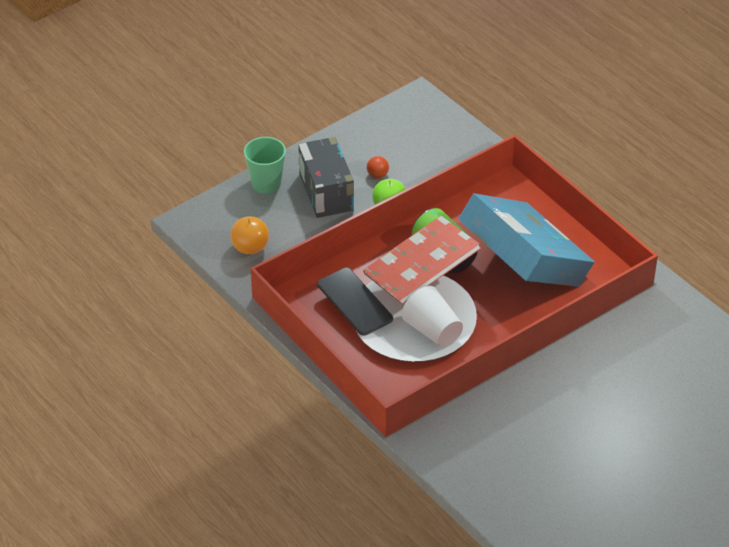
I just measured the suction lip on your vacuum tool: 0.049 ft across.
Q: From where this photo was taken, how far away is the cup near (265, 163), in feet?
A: Approximately 12.1 ft.
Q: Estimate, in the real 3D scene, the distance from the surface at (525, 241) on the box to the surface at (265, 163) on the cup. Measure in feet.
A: Approximately 1.9 ft.
